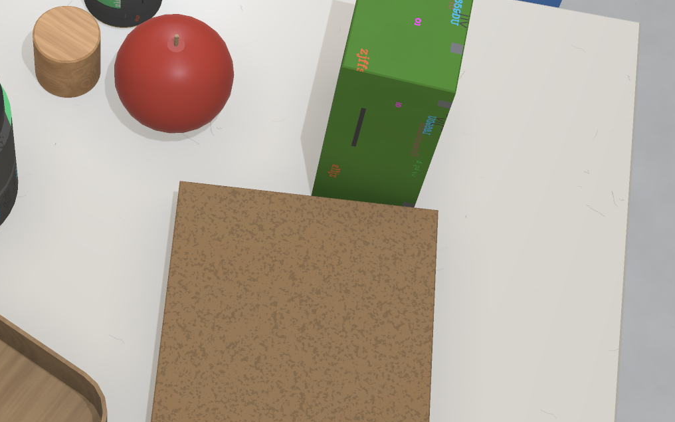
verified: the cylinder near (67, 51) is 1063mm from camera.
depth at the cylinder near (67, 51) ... 1063mm
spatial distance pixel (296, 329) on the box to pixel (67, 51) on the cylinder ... 229mm
